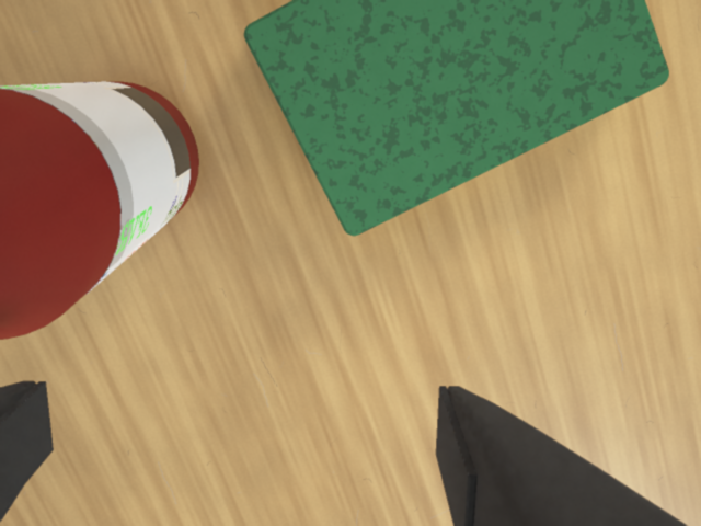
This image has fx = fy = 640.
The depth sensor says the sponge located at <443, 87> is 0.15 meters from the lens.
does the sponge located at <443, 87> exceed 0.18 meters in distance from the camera No.
